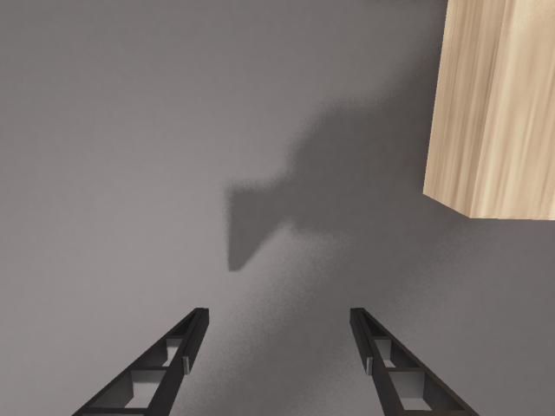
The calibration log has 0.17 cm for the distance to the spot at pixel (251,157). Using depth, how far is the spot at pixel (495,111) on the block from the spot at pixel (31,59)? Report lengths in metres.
0.189 m
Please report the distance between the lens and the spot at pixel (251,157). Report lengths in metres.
0.17 cm can't be right. It looks like about 0.167 m.
